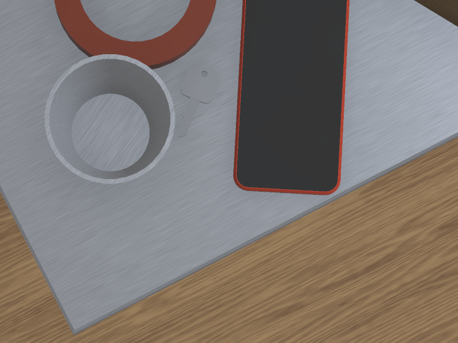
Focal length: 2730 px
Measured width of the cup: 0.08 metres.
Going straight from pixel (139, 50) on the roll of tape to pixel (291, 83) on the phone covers 0.1 metres.
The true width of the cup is 0.08 metres.
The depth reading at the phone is 1.78 metres.
